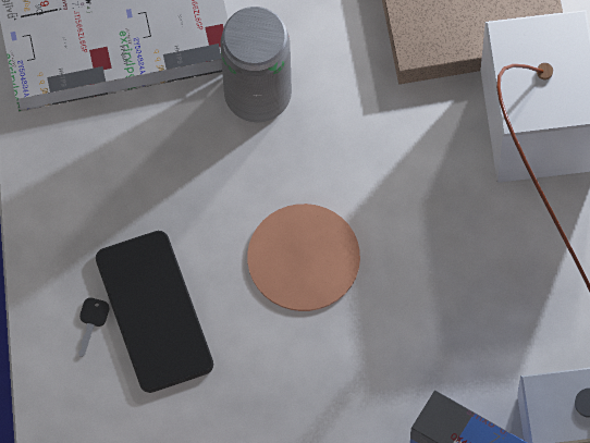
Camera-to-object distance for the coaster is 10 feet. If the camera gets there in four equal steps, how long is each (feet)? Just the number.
2.5
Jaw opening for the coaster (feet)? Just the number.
0.3
